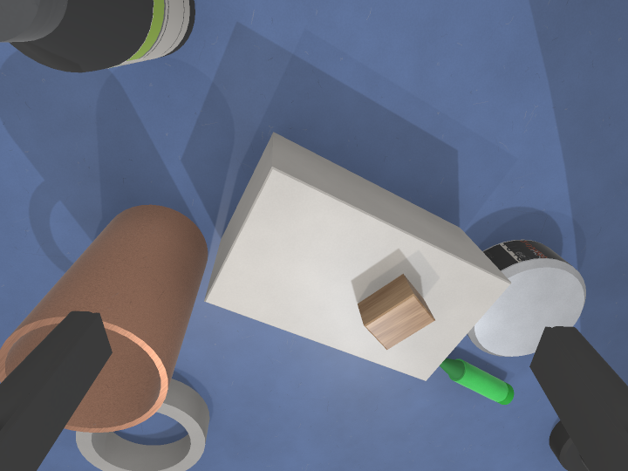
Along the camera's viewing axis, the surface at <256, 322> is 11.8 inches out.
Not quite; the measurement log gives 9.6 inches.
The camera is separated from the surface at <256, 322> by 9.6 inches.
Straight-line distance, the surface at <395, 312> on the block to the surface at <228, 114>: 4.6 inches.
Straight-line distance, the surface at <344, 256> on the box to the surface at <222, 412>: 7.2 inches.
